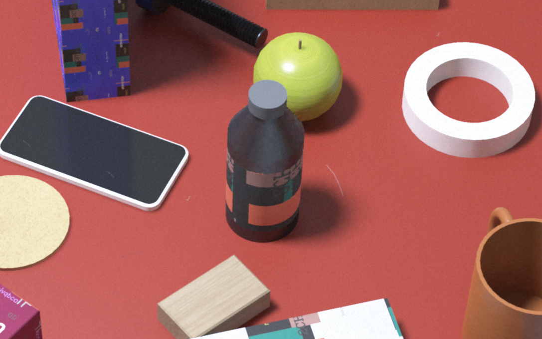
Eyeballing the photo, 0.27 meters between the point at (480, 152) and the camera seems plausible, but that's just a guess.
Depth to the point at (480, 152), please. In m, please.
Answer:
1.62 meters
